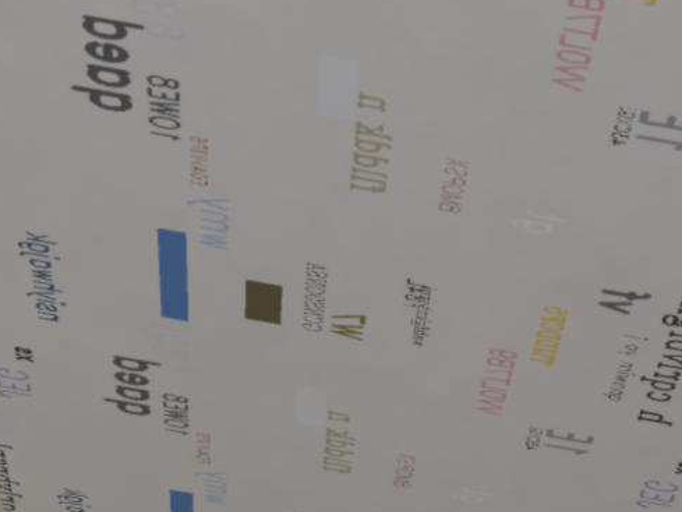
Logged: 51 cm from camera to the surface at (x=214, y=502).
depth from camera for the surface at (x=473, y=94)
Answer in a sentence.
Along the camera's viewing axis, the surface at (x=473, y=94) is 35.1 cm out.
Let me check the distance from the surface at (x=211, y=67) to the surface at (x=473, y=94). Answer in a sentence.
The straight-line distance between the surface at (x=211, y=67) and the surface at (x=473, y=94) is 3.5 cm.
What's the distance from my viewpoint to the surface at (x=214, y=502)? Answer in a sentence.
Measured from the camera, the surface at (x=214, y=502) is 51 cm away.
